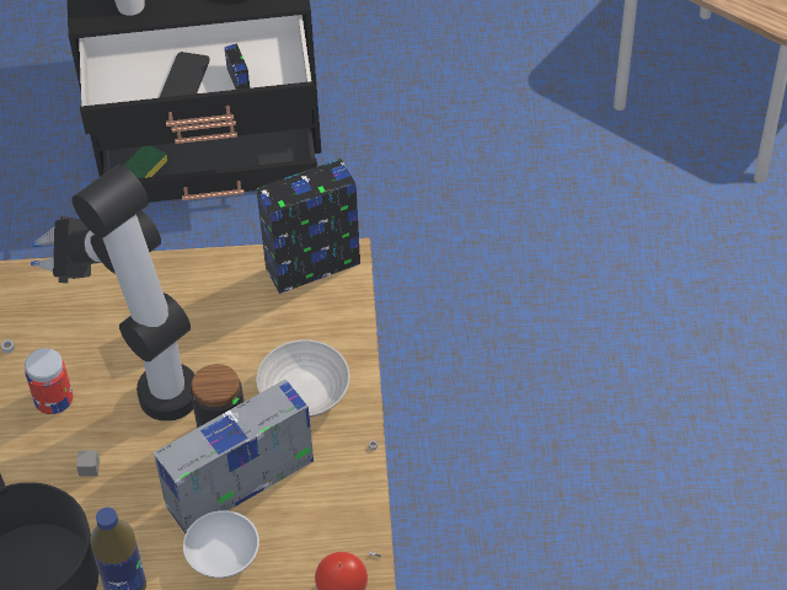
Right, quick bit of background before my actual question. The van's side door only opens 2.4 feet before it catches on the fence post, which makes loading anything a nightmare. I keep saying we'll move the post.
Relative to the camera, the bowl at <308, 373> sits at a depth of 9.9 feet.
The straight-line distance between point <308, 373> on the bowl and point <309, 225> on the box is 0.8 feet.
